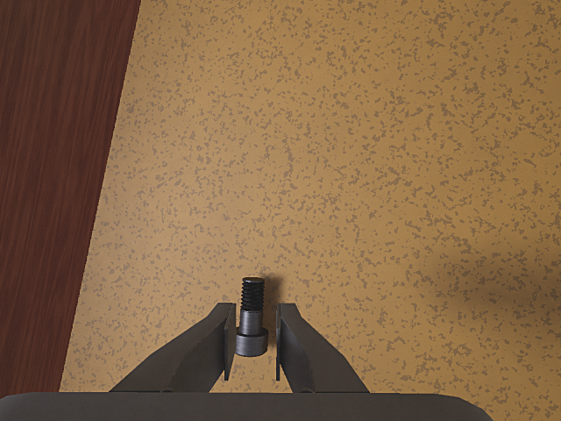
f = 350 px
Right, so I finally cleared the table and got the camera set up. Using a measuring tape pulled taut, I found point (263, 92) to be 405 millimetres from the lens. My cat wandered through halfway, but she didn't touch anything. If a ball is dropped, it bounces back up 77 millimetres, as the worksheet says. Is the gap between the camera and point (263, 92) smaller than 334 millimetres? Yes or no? no
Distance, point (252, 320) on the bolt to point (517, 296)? I get 263 millimetres.
